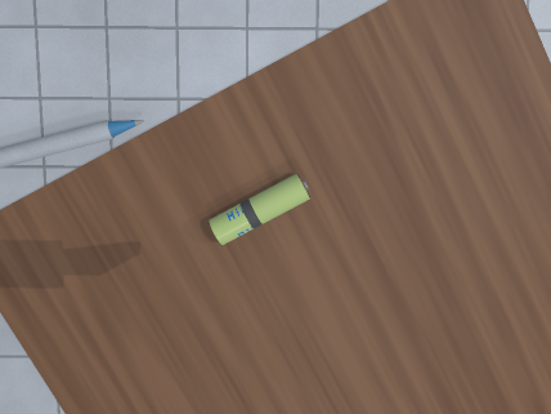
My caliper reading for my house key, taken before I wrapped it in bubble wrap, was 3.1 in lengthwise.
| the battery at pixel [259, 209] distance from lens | 12 in |
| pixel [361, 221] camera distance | 12.7 in |
